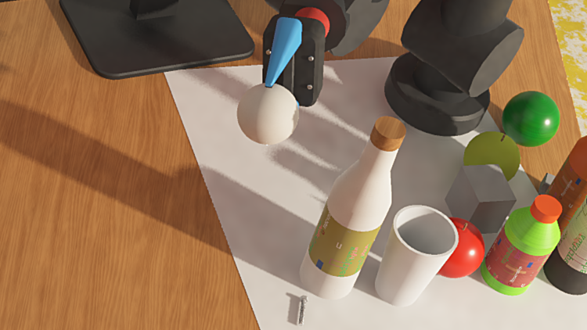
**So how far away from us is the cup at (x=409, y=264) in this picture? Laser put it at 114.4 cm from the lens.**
114.4 cm.

